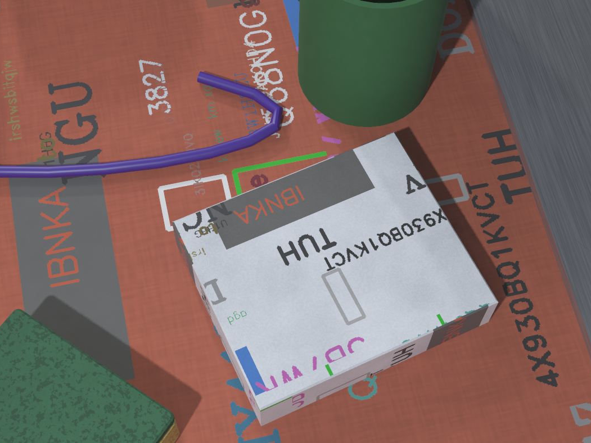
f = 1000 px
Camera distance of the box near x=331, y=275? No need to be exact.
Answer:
roughly 44 cm
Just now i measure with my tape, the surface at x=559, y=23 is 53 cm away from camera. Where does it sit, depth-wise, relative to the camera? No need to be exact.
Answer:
53 cm
